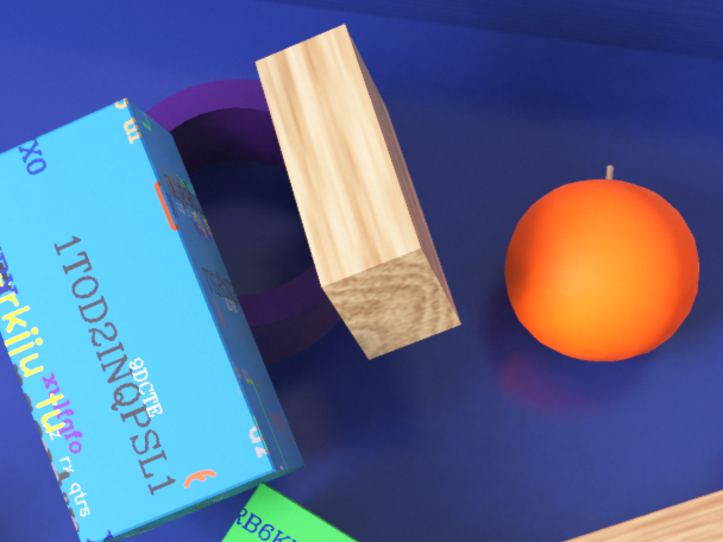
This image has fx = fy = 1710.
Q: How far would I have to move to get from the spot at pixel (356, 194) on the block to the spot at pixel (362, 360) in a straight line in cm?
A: The vector from the spot at pixel (356, 194) on the block to the spot at pixel (362, 360) has a length of 11.9 centimeters.
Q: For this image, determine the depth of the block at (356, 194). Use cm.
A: Relative to the camera, the block at (356, 194) sits at a depth of 56.1 centimeters.
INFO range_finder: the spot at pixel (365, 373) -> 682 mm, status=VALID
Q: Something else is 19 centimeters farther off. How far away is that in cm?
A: That would be 87.2 centimeters.
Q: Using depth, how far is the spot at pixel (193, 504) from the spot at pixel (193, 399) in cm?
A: Between the spot at pixel (193, 504) and the spot at pixel (193, 399), the distance is 3.4 centimeters.
